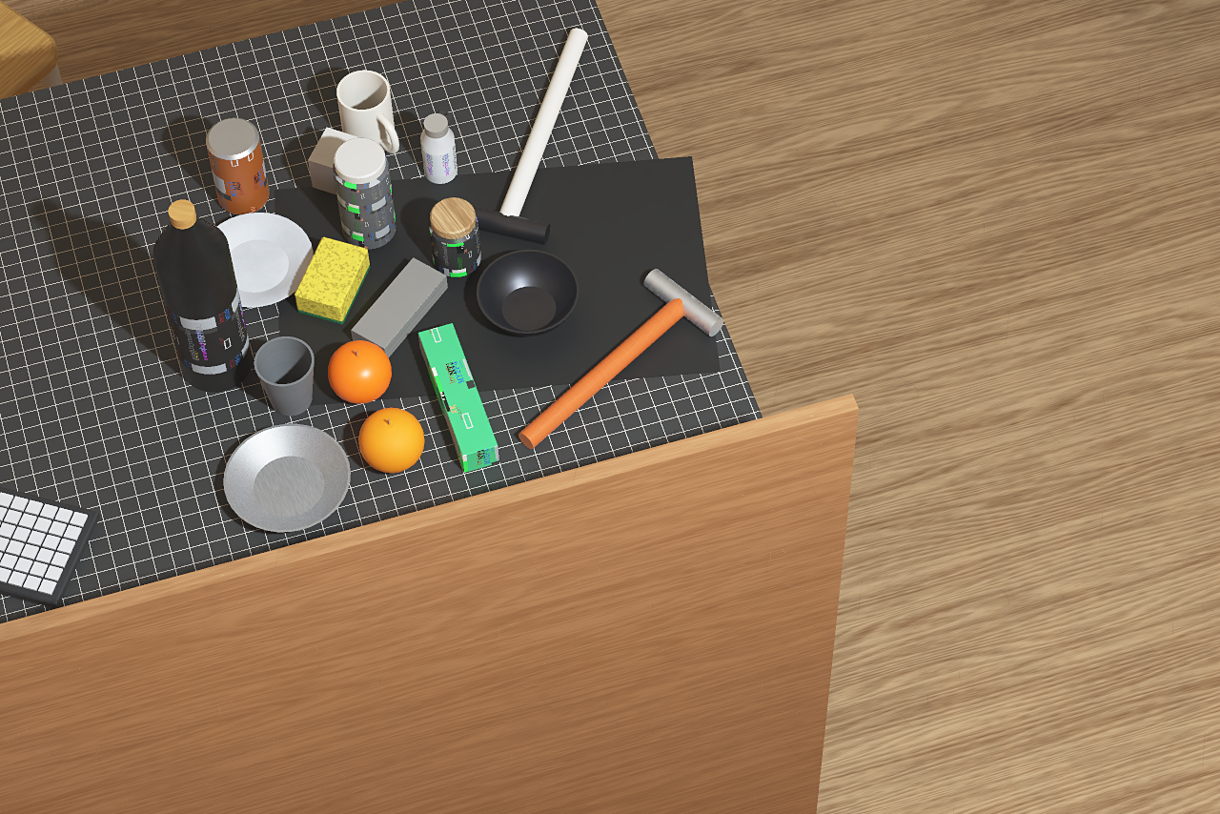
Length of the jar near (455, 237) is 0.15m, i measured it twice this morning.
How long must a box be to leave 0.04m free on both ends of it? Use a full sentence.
That would be 0.23m.
